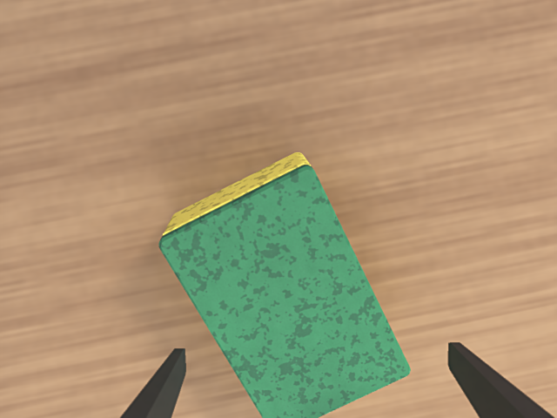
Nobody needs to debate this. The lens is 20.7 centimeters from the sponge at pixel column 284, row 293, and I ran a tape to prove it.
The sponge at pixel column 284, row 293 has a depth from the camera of 20.7 centimeters.
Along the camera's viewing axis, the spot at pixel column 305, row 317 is 21.1 centimeters out.
